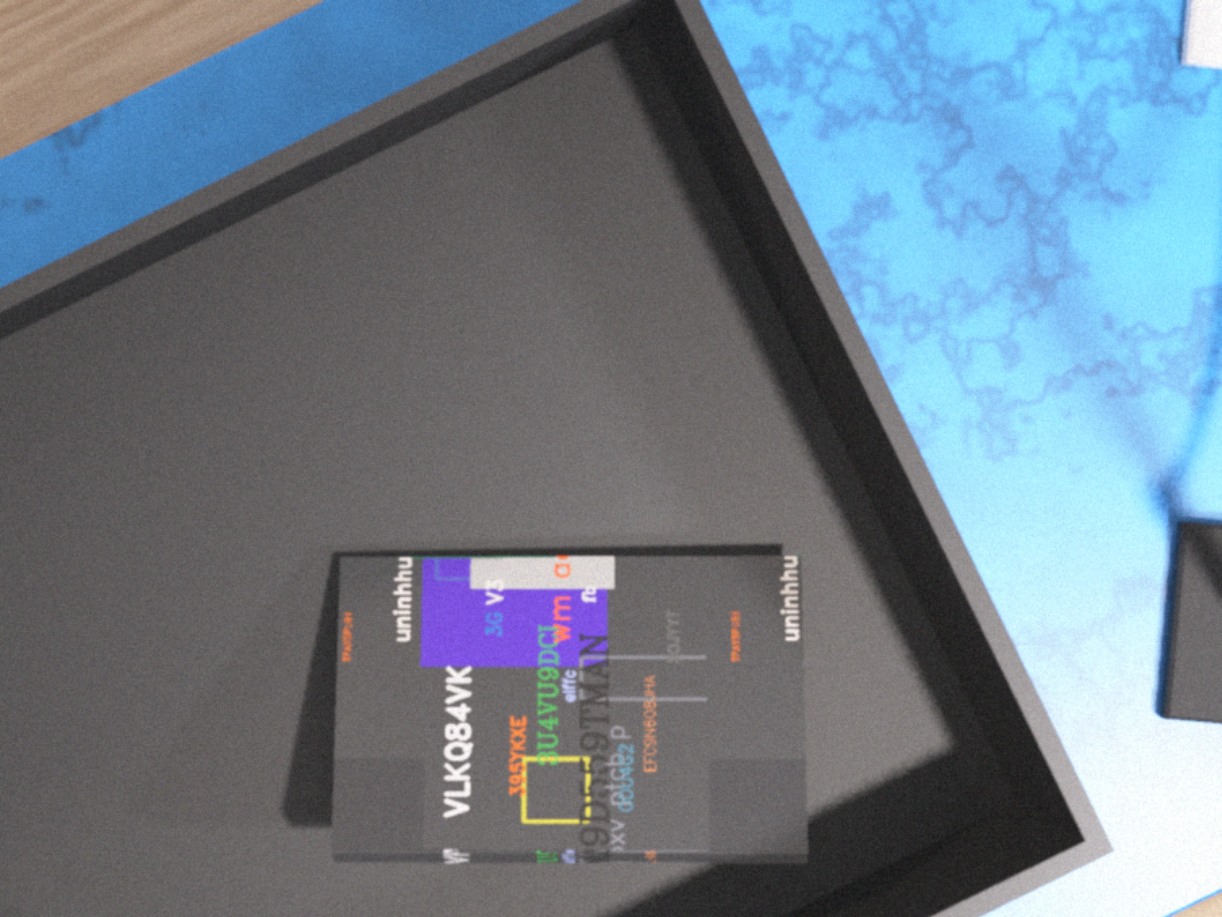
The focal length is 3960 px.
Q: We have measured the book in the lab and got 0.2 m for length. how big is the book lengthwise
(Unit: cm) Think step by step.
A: Actual size = 20.0 cm (from the question)
Answer: 20.0 cm
